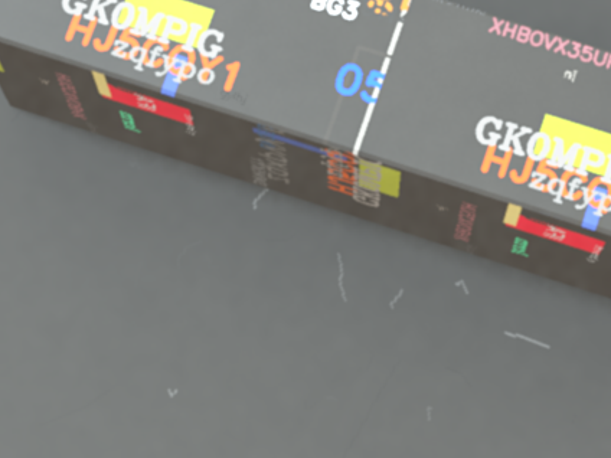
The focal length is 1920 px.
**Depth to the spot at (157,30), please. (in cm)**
39.8

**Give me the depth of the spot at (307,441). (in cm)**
42.1

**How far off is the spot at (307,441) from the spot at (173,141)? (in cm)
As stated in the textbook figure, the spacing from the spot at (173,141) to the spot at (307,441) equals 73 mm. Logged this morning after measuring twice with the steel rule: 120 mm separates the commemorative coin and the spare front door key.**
7.3

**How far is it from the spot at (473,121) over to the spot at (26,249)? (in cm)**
11

